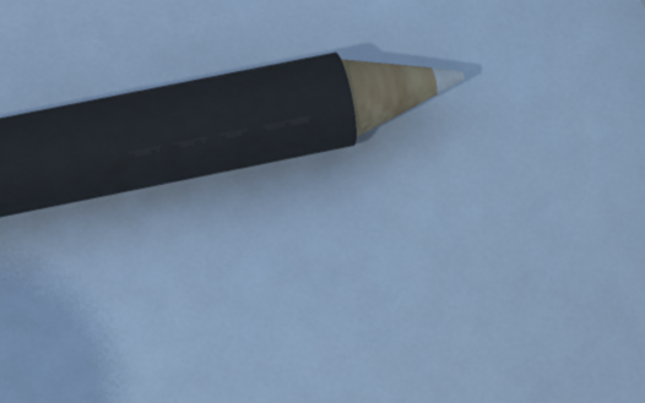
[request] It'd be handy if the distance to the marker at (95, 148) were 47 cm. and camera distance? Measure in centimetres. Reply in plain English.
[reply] The camera is 25 cm from the marker at (95, 148).
